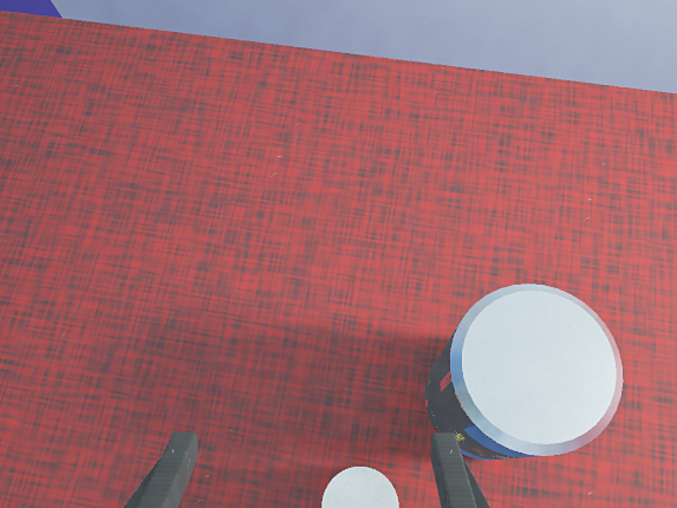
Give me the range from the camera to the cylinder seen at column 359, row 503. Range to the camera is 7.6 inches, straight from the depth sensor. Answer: 7.6 inches
